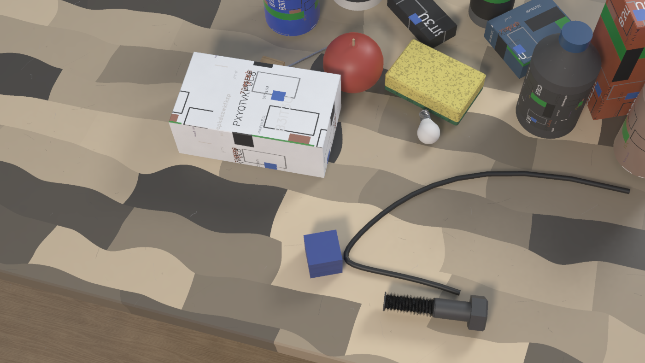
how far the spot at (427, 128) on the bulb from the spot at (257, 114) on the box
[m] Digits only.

0.185

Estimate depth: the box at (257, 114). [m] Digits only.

0.865

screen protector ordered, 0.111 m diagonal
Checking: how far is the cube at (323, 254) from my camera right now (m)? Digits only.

0.82

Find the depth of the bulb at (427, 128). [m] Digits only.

0.898

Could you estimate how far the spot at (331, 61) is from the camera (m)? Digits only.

0.912

